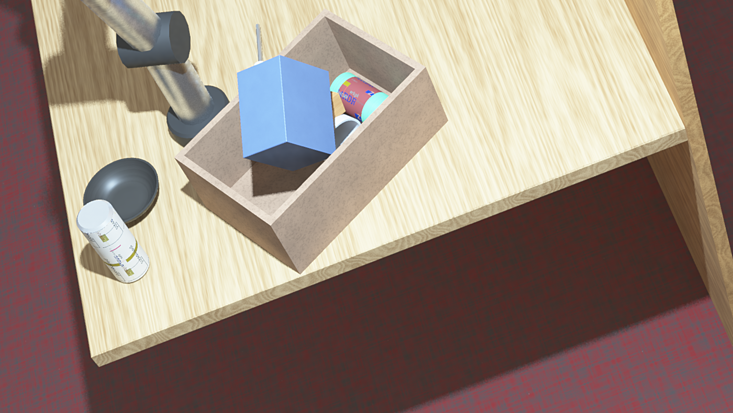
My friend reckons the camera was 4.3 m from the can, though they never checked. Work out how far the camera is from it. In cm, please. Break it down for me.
Real size ≈ 5.2 cm
Edges: (97, 252), (128, 229)
Size in the image = √((128 − 97)² + (252 − 229)²) = 39 px
Focal length ≈ 1750 px
Depth = focal length × real size / size in the image = 1750 × 5.2 / 39 = 233.3 cm
